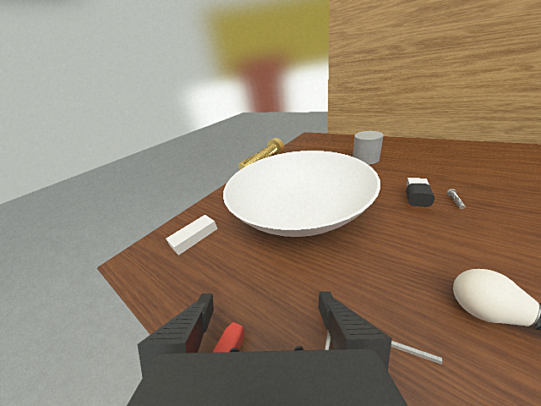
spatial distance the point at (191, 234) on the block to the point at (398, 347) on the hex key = 0.222 meters
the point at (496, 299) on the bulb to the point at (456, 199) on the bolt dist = 0.155 meters
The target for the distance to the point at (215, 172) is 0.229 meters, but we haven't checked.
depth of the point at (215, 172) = 2.701 meters
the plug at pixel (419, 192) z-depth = 0.243 meters
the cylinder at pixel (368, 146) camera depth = 0.342 meters
